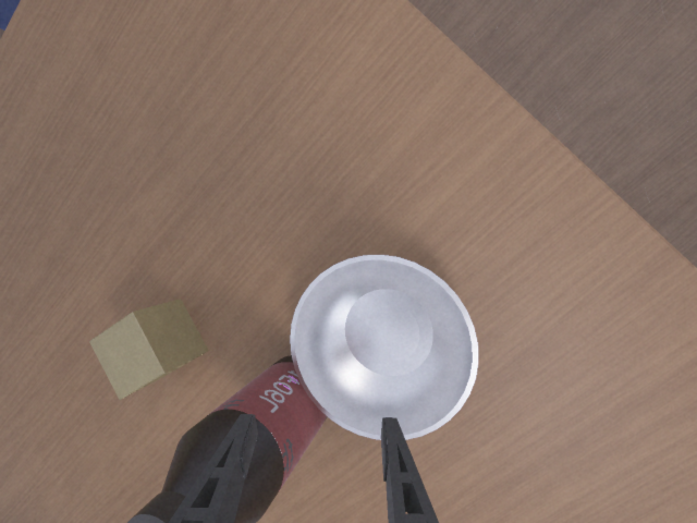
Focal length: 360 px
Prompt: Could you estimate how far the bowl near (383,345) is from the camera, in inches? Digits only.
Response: 10

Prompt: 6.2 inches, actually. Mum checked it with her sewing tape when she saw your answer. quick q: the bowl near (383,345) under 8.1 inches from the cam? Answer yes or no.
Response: yes

